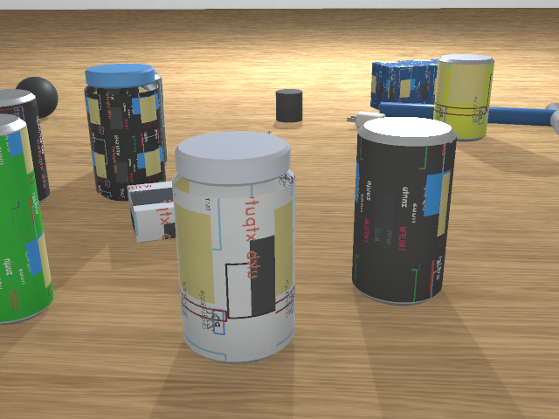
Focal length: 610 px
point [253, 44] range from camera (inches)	78.4
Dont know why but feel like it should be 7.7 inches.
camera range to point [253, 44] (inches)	78.4
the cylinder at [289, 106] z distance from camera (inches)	37.4
